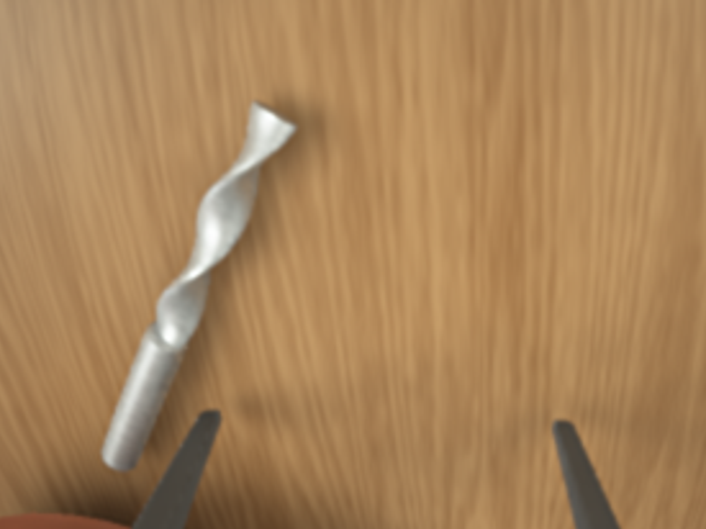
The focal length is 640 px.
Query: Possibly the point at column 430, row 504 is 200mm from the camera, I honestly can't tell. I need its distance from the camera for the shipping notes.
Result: 170mm
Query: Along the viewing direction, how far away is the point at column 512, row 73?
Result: 120mm
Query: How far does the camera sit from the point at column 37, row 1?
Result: 120mm
